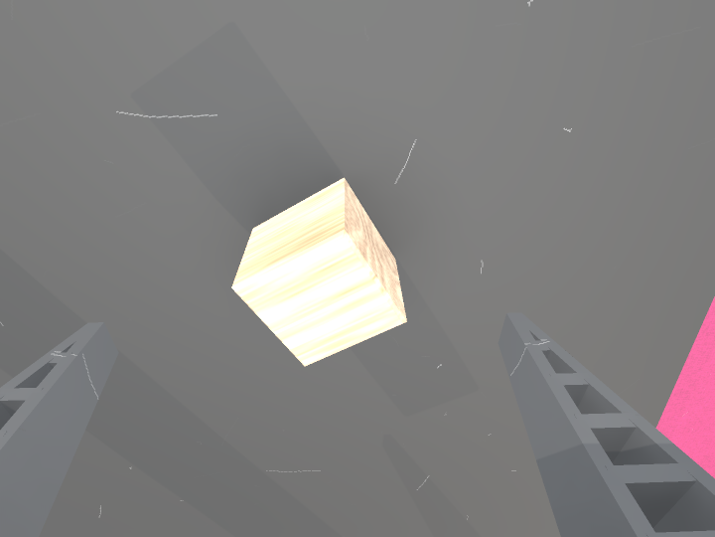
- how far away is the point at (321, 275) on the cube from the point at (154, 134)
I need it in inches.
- Approx. 3.3 inches.
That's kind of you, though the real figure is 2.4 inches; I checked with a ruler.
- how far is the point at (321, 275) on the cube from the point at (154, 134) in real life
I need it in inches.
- 2.4 inches.
